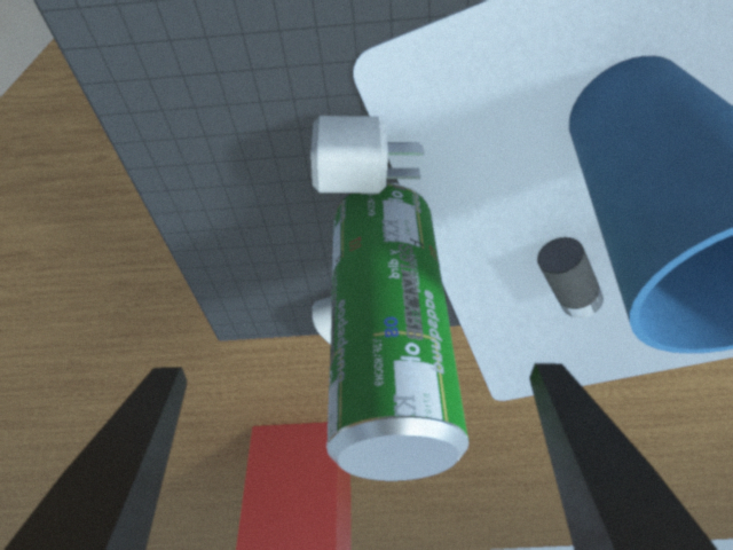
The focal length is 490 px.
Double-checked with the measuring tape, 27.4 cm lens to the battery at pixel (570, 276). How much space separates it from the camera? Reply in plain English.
Depth: 27.4 cm.

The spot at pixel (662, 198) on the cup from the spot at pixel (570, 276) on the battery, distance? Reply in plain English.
It comes to 12.3 cm.

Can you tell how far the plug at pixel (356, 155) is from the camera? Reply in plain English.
20.5 cm.

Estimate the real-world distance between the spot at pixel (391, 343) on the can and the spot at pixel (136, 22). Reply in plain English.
I get 16 cm.

